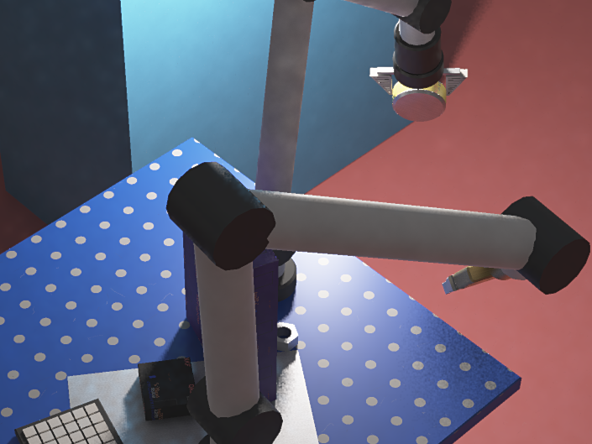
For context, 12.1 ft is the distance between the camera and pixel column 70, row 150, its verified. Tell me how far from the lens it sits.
12.1 ft
